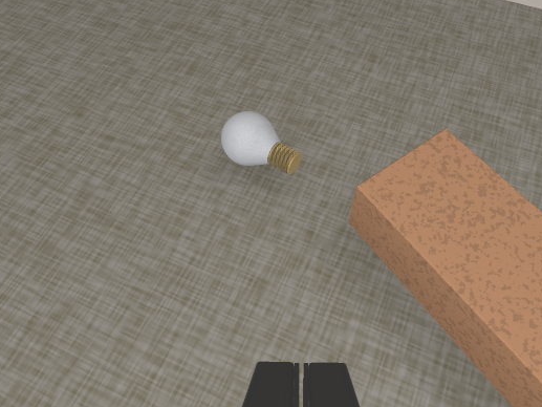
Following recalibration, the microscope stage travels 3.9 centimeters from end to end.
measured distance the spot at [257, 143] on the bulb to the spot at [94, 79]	13.9 centimeters
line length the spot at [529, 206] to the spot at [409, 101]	11.3 centimeters
